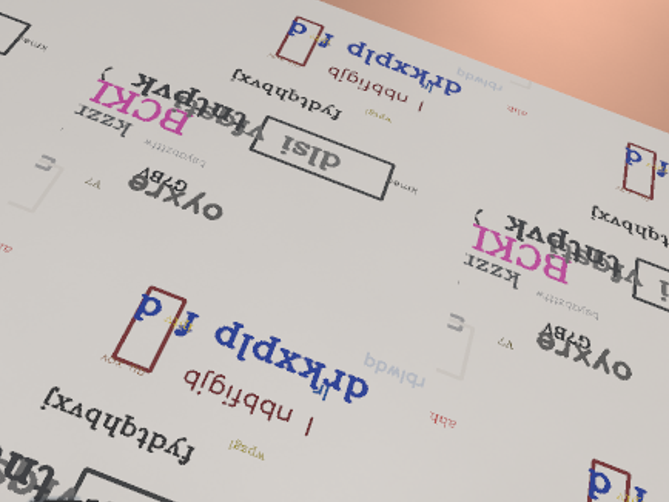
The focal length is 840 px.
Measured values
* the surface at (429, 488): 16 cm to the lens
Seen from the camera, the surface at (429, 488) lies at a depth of 16 cm.
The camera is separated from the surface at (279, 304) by 17.6 cm.
